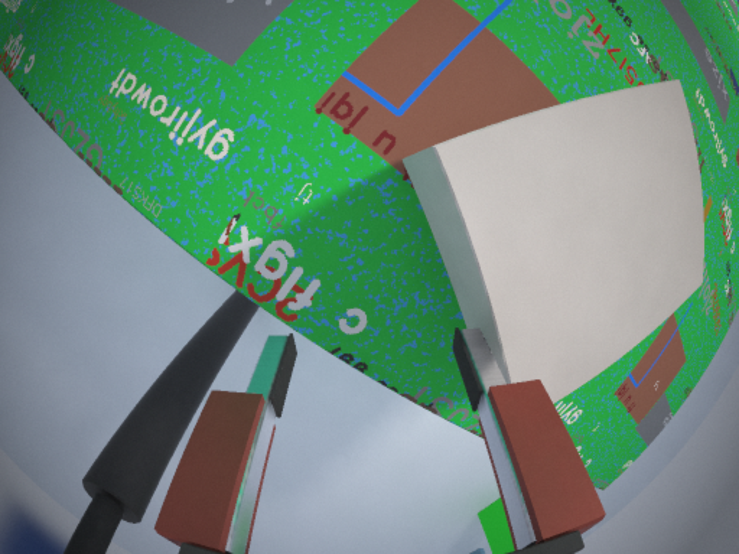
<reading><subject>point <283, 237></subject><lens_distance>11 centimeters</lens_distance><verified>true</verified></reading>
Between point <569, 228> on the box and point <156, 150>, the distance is 14.8 centimeters.
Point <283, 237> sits 11 centimeters from the camera.
